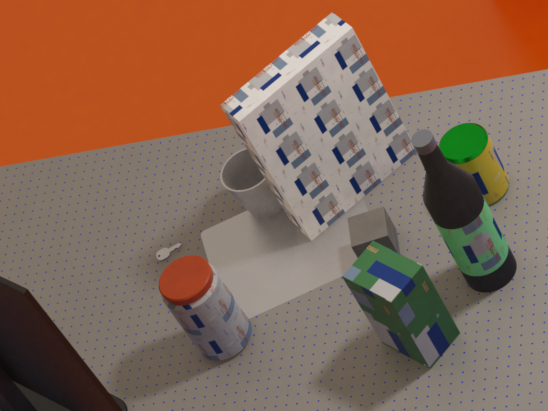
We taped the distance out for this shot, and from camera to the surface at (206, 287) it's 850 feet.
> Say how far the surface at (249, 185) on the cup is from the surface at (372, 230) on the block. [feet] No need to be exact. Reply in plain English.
approx 1 foot
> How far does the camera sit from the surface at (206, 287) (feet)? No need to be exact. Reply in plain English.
About 10 feet, going by the photo. Is 850 feet a typo?
